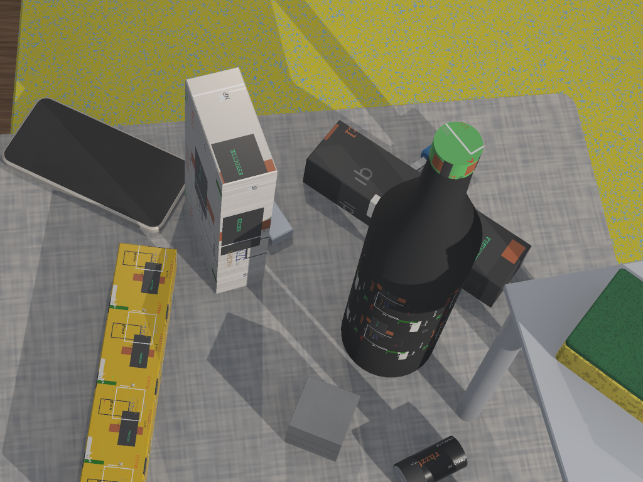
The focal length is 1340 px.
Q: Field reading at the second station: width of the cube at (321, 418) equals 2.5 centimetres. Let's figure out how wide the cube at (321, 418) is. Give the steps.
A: Physical size ≈ 2.5 cm (from the question)
There's nothing to calculate: the width is 2.5 cm.
